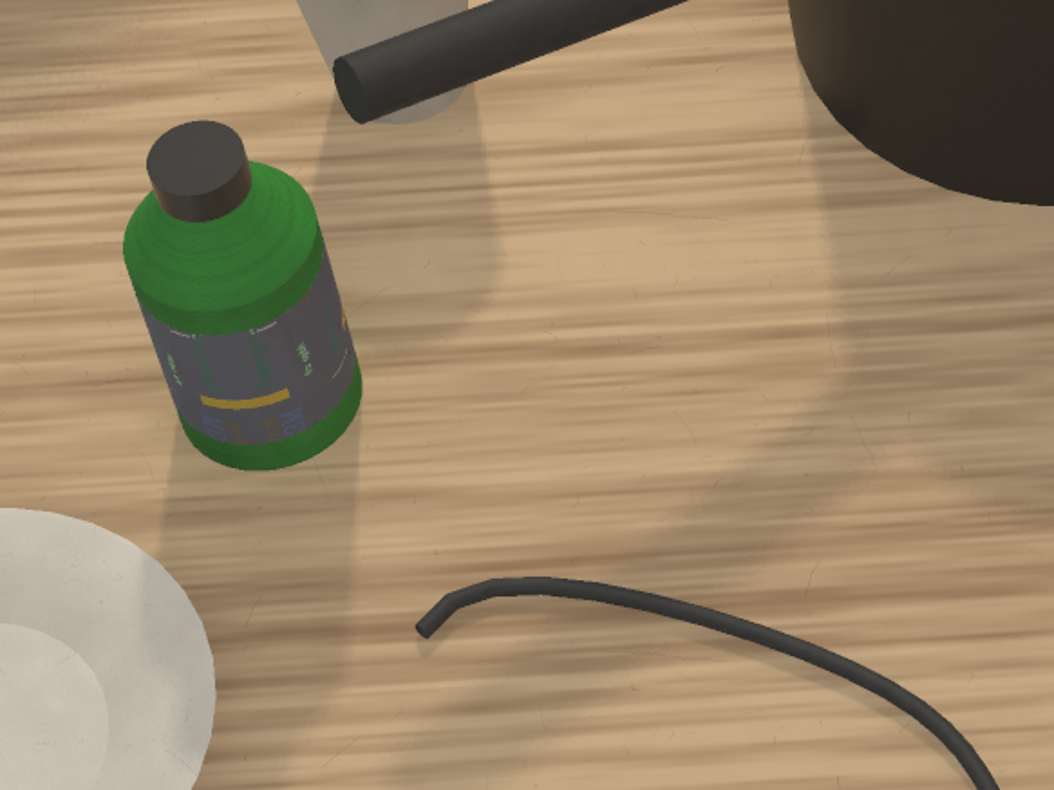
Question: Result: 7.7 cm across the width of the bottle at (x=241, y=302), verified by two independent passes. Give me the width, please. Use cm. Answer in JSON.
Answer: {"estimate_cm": 7.7}

